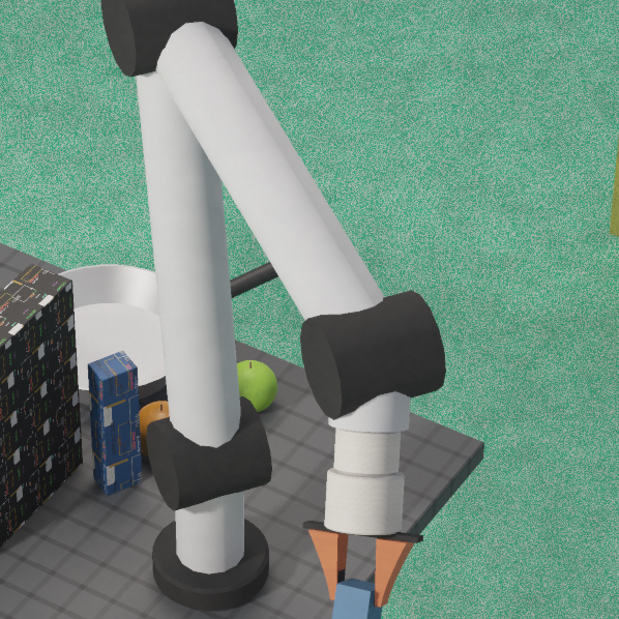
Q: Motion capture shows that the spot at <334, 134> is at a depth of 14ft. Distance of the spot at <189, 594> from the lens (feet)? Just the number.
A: 8.9
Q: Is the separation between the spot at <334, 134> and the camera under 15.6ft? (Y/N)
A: Y.
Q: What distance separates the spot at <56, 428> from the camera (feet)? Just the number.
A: 9.2
